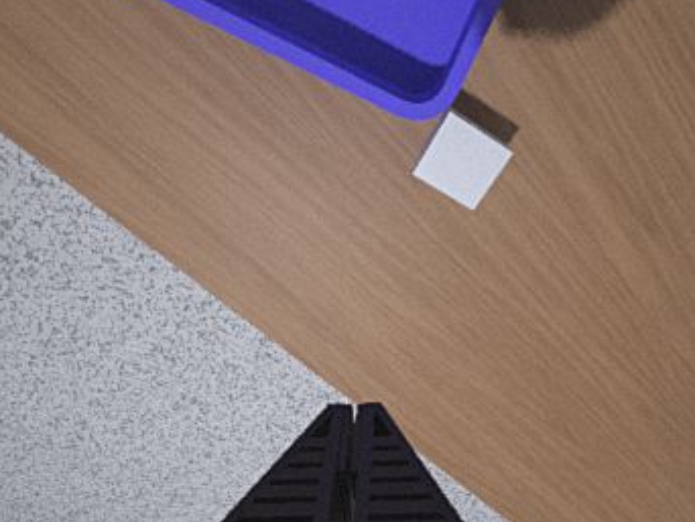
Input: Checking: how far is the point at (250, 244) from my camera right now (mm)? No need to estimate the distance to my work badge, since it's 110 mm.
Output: Roughly 318 mm.
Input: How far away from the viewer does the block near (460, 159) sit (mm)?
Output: Maybe 247 mm.
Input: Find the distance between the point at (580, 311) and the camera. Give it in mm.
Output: Close to 304 mm.
